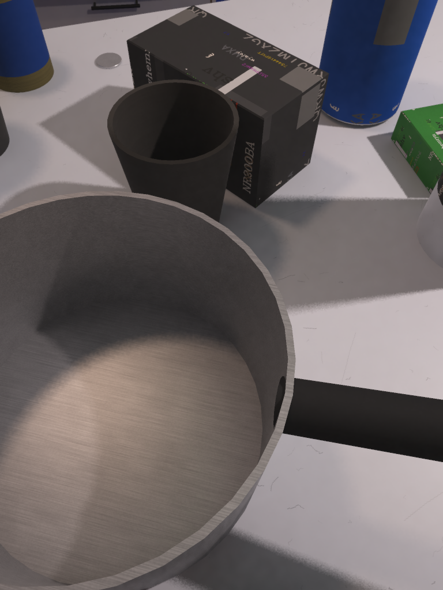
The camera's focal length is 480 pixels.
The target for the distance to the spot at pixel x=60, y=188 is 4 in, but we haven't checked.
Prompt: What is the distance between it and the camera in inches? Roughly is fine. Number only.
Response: 15

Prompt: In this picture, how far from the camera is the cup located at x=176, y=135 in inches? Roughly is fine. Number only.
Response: 13

